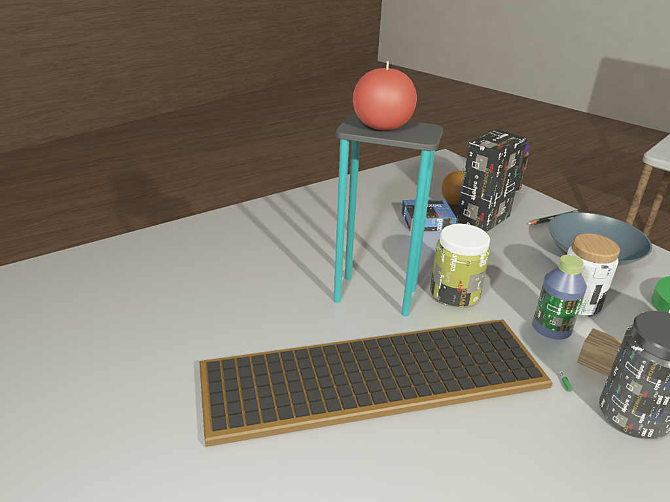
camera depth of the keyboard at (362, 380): 71 cm
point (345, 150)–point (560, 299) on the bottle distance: 35.8 cm
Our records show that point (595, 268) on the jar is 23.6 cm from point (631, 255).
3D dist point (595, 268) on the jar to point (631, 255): 23.6 cm
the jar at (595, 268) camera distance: 81.3 cm
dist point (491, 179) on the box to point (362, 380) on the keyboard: 48.5 cm
